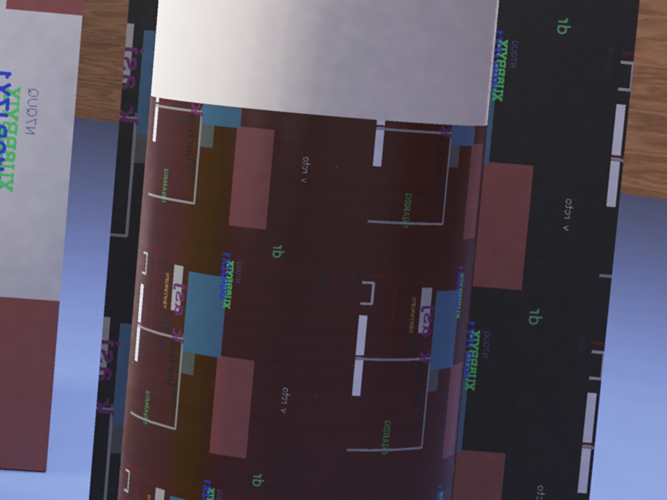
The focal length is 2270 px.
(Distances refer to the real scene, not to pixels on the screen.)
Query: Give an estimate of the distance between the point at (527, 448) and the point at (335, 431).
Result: 167 mm.
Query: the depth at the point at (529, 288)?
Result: 708 mm.
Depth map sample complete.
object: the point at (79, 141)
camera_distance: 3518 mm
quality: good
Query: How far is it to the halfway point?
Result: 1759 mm.
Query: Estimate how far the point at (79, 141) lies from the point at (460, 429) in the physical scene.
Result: 2822 mm.
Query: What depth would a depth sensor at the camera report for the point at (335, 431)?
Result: 580 mm.
